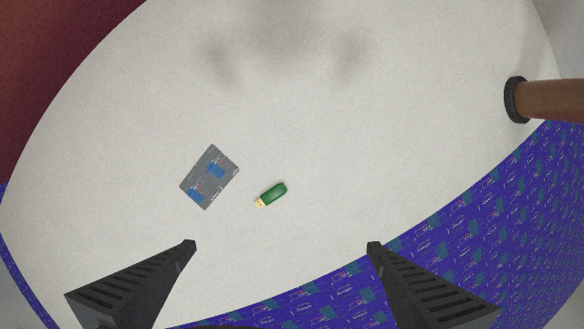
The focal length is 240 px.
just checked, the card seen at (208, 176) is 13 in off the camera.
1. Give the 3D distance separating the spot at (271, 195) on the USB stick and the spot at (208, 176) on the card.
3.7 in
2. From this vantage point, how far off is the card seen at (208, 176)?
13 in
